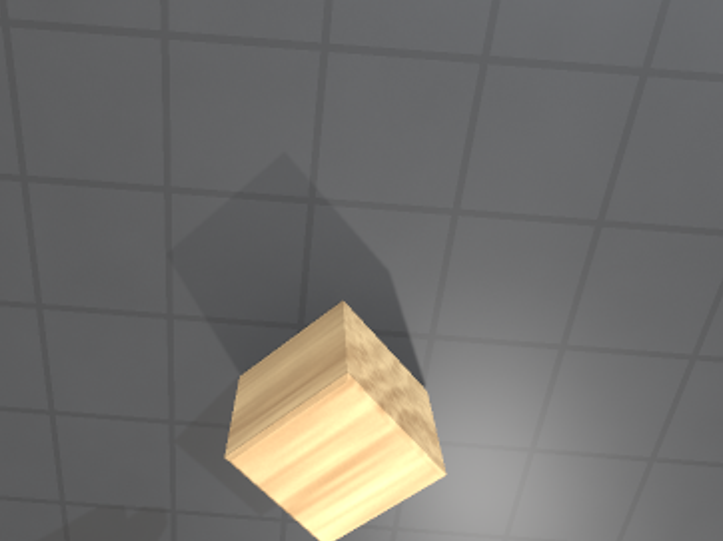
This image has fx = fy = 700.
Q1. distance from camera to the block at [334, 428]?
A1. It's roughly 0.179 m from the lens.

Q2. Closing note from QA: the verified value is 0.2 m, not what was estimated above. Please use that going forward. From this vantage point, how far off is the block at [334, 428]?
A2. From what you told me, 0.2 m.

